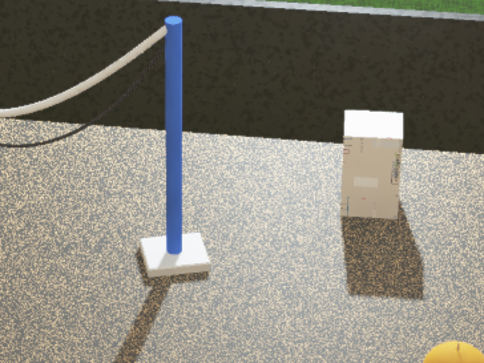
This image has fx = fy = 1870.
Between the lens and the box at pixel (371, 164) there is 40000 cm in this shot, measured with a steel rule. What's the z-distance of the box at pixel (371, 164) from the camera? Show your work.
40000 cm can't be right, so I'll go by the picture.
Physical span ≈ 7.6 cm
Edge pixels: (343, 163), (401, 166)
Span in pixels = √((401 - 343)² + (166 - 163)²) = 58 px
Distance from the camera = focal length × physical span / span in pixels = 1870 × 7.6 / 58 = 245.0 cm
